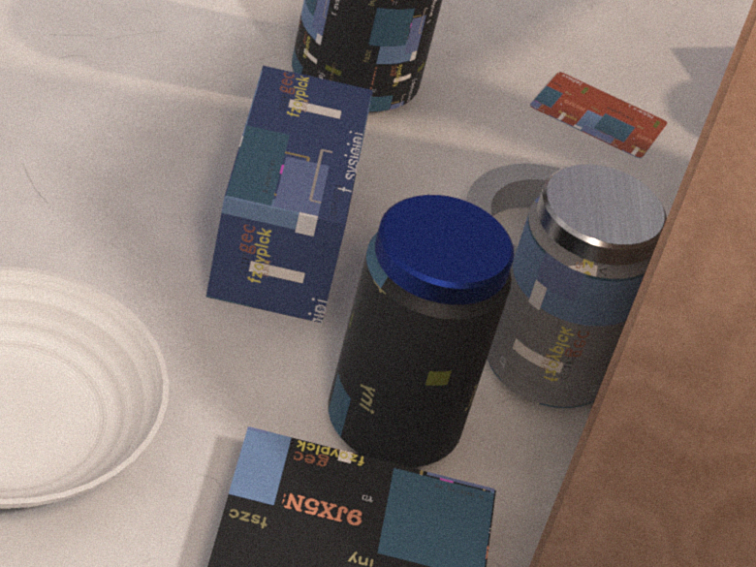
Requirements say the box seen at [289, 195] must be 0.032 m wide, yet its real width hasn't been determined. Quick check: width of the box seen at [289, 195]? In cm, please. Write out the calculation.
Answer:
Depth ~ 96.5 cm
Edges: (230, 180), (349, 207)
Span in the image = sqrt((349 - 230)**2 + (207 - 180)**2) = 122 px
Focal length ~ 1750 px
Real span = depth * span in the image / focal length = 96.5 * 122 / 1750 = 6.7 cm
